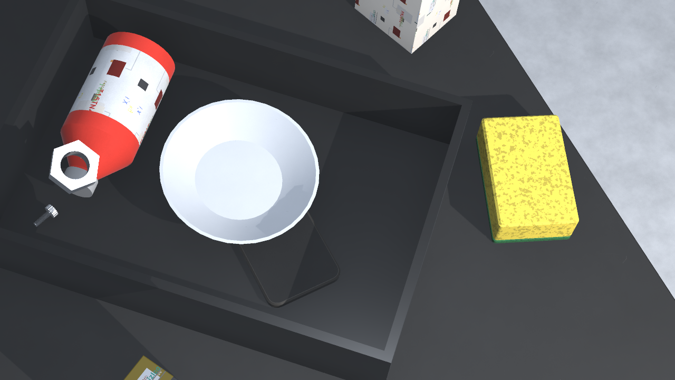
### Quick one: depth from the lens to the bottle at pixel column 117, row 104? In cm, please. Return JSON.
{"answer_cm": 102.7}

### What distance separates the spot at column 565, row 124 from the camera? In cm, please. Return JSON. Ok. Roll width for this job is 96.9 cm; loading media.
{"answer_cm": 208}

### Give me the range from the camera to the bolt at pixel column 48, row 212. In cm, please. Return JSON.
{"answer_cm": 104}

